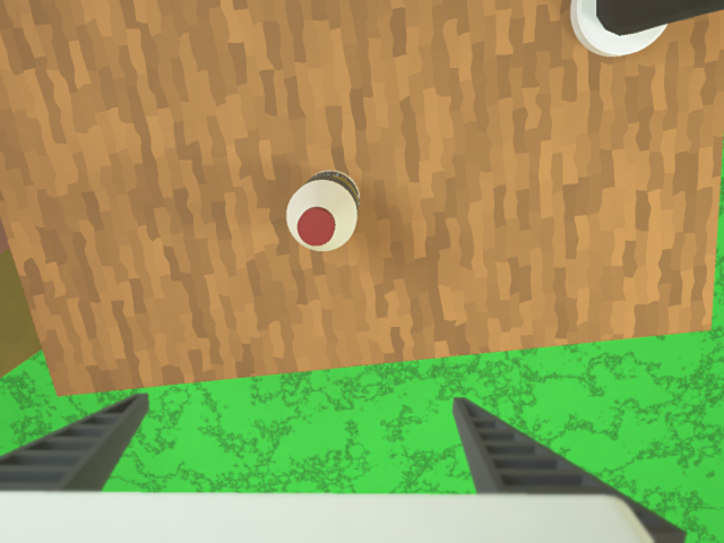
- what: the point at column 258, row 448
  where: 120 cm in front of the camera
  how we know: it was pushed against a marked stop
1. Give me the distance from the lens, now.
120 cm, going by the figure you gave.
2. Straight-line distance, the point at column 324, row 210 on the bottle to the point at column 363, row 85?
I get 15.2 cm.
